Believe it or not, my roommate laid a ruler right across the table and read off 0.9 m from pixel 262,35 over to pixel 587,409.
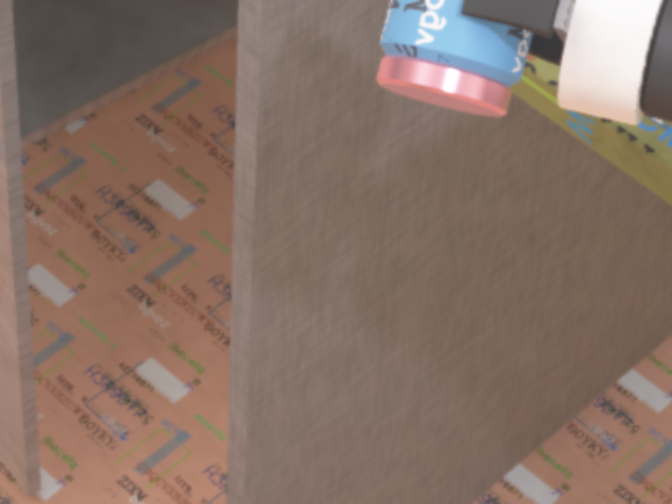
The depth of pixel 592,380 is 2.5 m.
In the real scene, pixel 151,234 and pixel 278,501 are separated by 0.6 m, point to point.
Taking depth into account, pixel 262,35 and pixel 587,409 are 0.9 m apart.
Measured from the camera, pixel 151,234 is 2.7 m away.
